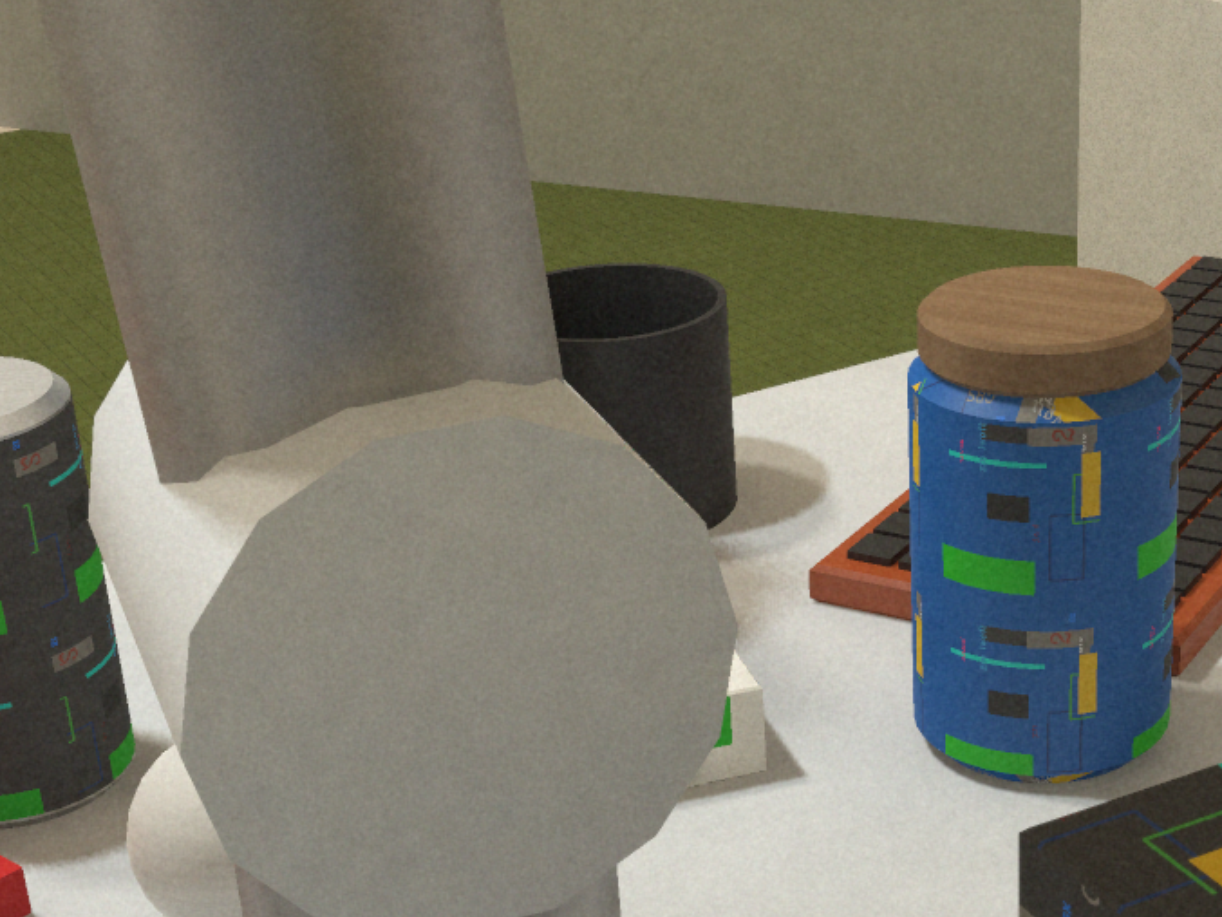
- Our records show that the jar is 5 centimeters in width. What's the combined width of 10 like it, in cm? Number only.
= 50
